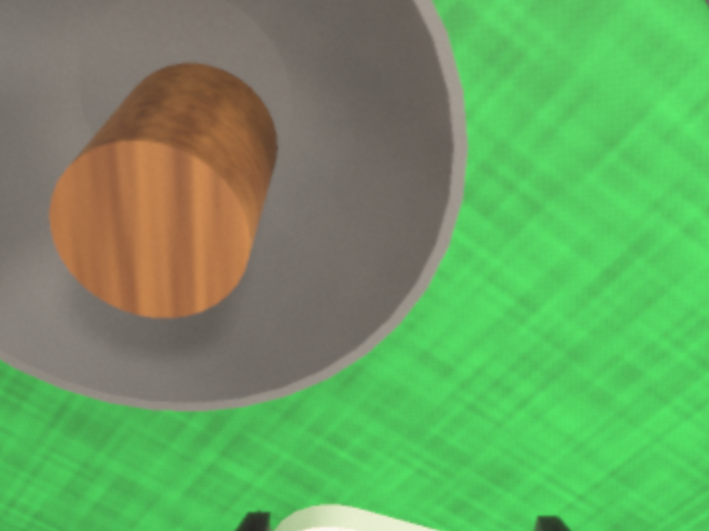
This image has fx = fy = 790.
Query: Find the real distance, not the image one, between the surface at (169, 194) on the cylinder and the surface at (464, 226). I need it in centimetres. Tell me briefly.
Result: I'd say 9.8 centimetres.
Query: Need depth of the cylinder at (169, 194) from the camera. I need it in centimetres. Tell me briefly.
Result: That's 16.6 centimetres.
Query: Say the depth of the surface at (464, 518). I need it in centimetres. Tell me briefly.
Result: Roughly 29.5 centimetres.
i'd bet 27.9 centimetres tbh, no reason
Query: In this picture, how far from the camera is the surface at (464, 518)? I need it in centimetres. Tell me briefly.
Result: 29.5 centimetres, roughly.
